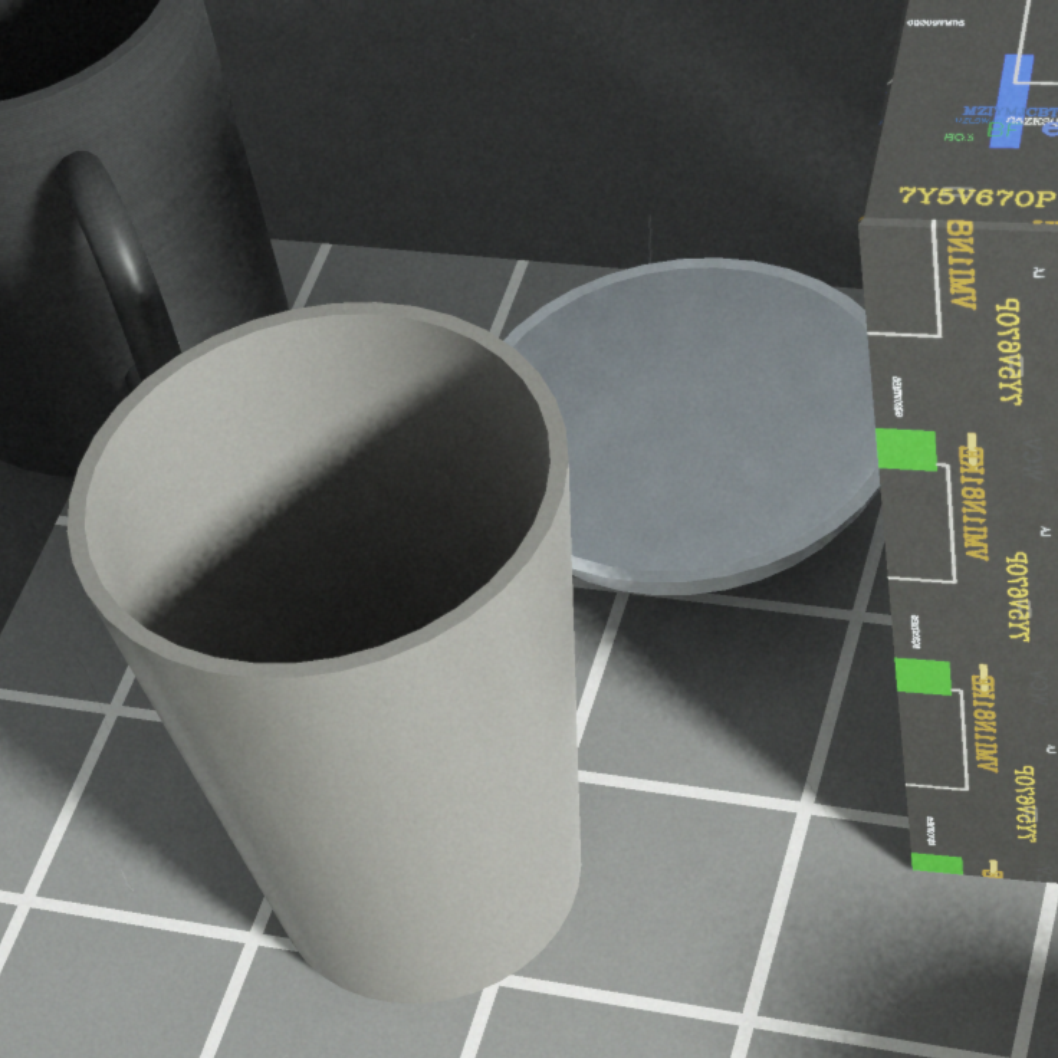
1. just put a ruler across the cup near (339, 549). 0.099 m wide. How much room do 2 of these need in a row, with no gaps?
0.198 m
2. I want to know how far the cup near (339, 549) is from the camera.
approximately 0.714 m
